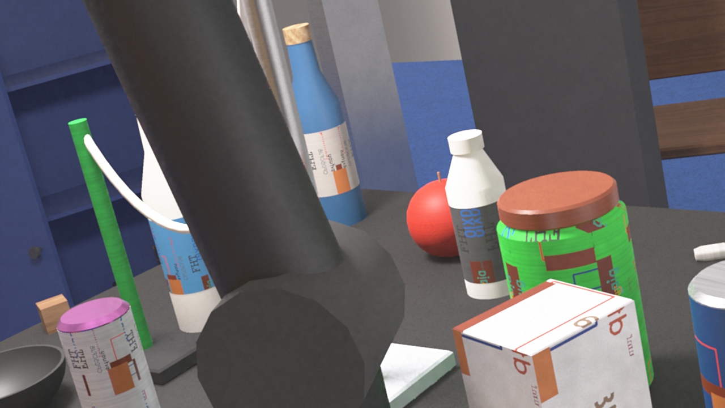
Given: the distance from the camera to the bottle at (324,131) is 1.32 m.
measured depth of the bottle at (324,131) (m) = 1.32
